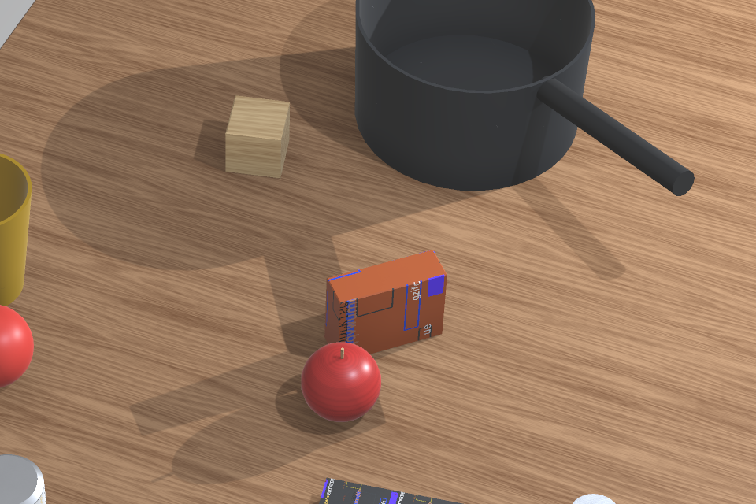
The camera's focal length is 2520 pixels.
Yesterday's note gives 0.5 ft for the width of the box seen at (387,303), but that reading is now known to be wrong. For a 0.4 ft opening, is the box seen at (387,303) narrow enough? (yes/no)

yes

